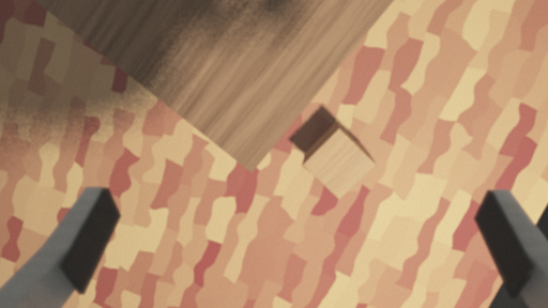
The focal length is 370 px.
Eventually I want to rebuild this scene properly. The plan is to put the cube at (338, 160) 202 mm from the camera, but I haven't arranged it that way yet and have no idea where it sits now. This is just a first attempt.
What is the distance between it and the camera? The depth is 245 mm.
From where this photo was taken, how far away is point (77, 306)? Point (77, 306) sits about 334 mm away.
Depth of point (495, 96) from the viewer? The depth is 256 mm.
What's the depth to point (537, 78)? About 250 mm.
